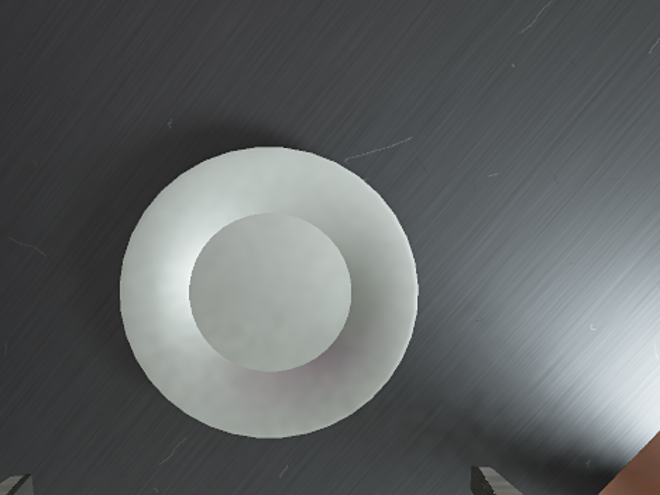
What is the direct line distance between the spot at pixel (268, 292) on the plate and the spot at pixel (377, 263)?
6.6cm.
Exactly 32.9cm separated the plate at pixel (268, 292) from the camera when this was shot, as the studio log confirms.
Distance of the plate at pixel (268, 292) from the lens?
32.9cm.
